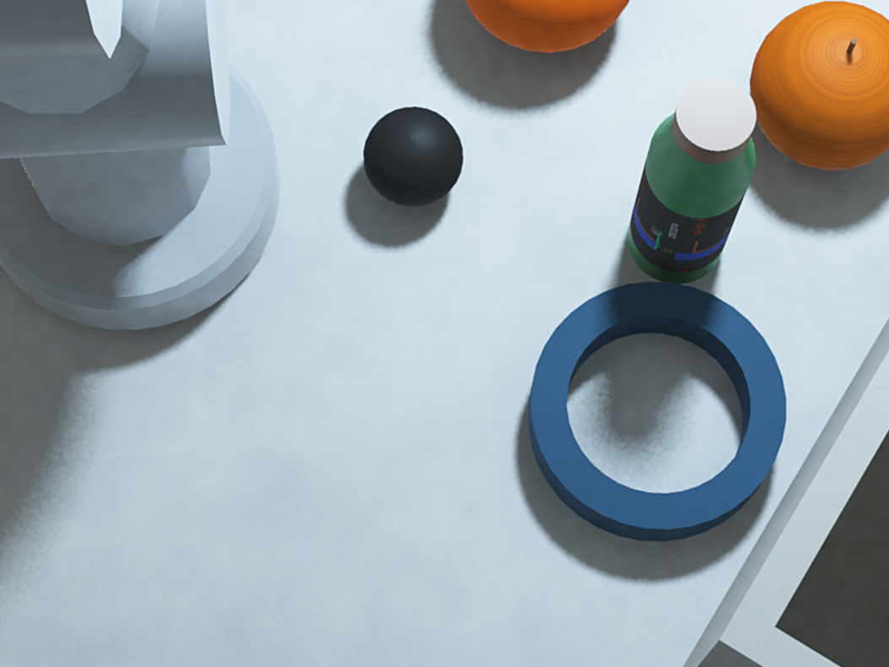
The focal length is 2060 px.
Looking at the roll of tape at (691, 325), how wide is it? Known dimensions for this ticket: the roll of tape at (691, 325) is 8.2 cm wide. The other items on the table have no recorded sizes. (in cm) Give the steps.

True span ≈ 8.2 cm, as given
There's nothing to calculate: the width is 8.2 cm.
